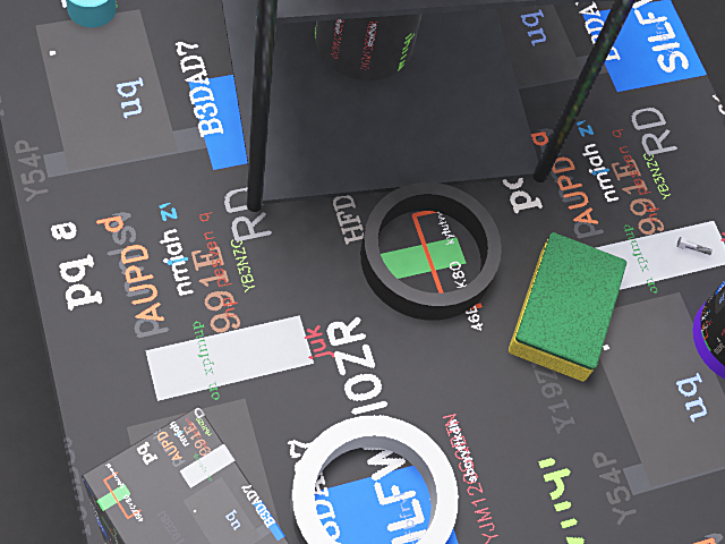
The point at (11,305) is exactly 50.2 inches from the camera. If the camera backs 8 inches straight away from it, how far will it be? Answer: It works out to 58.2 inches.
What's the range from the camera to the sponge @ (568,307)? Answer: The camera is 27.1 inches from the sponge @ (568,307).
